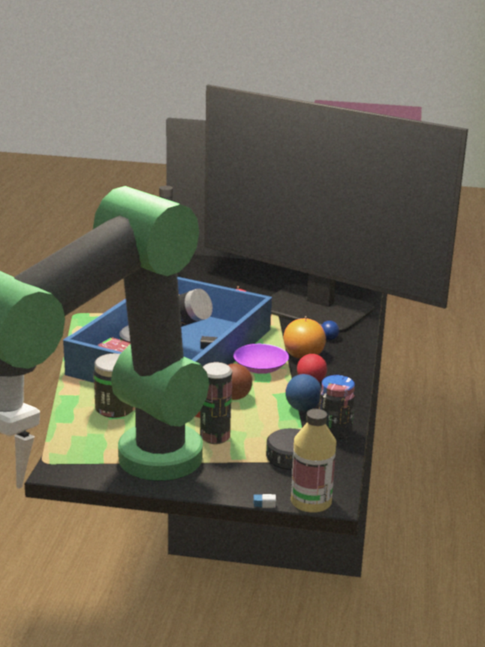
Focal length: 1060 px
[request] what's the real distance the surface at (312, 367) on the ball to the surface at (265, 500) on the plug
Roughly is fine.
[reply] Straight line: 0.4 metres.
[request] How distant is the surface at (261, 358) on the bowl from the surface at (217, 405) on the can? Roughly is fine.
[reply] ~0.3 metres
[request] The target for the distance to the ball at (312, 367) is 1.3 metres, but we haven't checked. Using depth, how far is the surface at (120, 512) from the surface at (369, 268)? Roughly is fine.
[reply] It's about 1.4 metres.
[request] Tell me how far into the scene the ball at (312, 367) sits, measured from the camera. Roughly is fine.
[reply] I'd say 2 metres.
